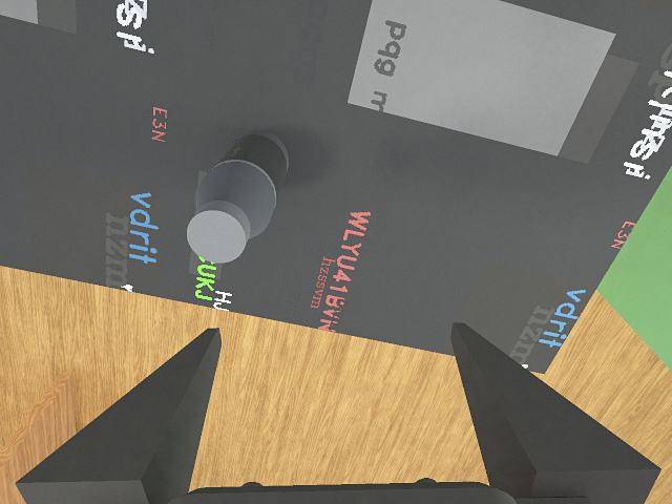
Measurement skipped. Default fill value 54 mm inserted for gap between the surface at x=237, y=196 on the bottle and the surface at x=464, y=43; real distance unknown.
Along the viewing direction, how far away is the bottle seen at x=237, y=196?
242 mm
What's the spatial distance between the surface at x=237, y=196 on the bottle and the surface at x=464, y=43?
194 mm
